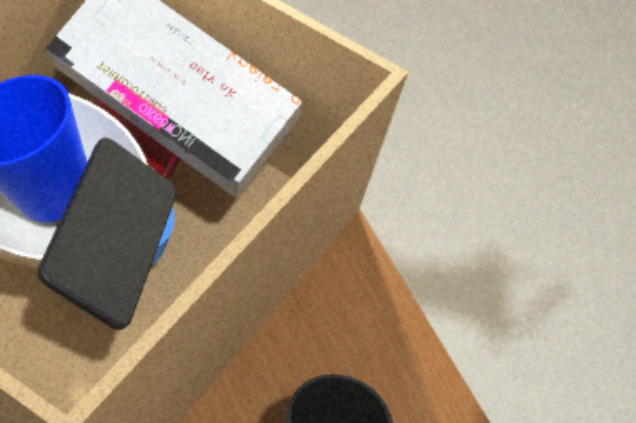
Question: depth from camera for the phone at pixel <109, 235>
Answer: Around 67.5 cm.

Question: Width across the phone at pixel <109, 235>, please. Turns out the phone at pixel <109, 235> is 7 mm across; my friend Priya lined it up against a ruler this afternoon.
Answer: 7 mm can't be right. It looks like about 7 cm.

